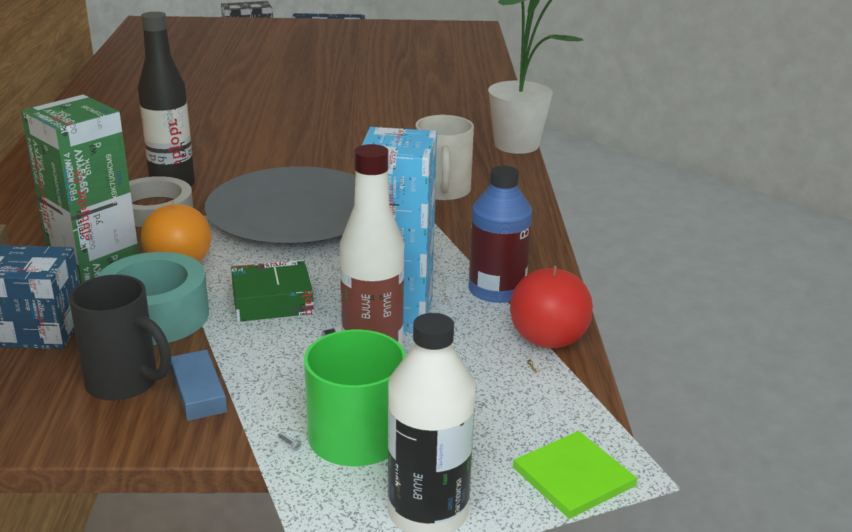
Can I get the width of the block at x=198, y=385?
3.8 cm
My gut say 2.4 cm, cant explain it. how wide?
3.8 cm
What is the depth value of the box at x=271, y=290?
105.7 cm
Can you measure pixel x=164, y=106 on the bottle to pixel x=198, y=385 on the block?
49 cm
